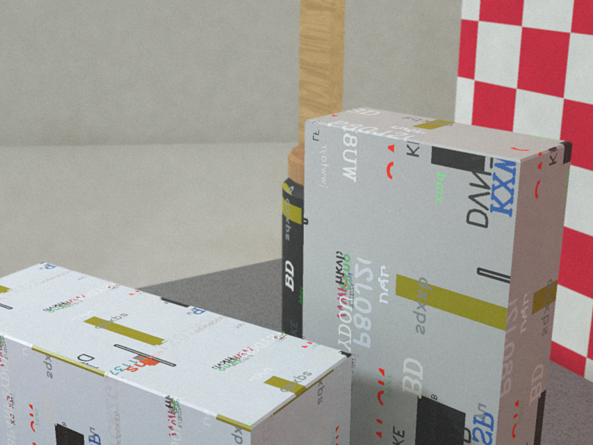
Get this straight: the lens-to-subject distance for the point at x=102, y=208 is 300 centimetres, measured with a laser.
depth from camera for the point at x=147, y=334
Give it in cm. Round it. About 35 centimetres
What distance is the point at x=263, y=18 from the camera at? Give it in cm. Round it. About 376 centimetres
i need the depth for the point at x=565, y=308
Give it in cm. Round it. About 69 centimetres
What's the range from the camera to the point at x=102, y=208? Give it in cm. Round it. 300 centimetres
